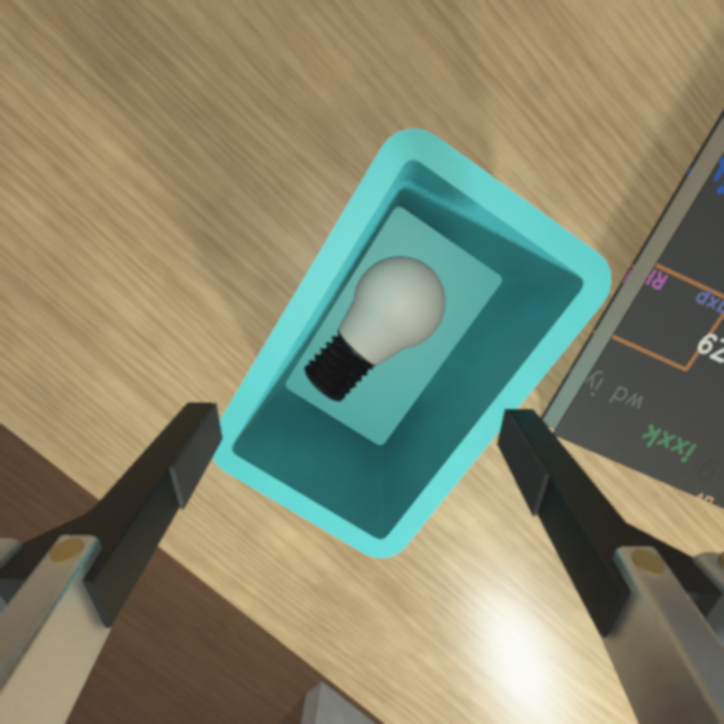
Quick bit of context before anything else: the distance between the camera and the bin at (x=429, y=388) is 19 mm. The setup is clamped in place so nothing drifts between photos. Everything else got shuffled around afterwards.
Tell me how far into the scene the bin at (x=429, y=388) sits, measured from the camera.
Roughly 19.2 cm. The 19 mm figure must have the wrong number or unit.
